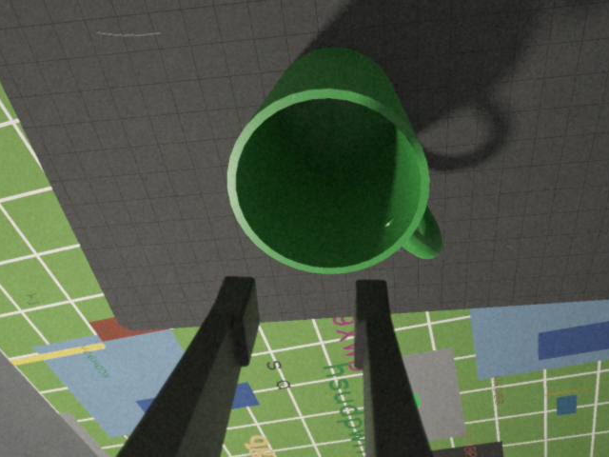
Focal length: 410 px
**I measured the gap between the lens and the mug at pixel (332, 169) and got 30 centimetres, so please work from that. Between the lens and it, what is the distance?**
30 centimetres

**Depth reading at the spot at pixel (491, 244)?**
32.5 centimetres

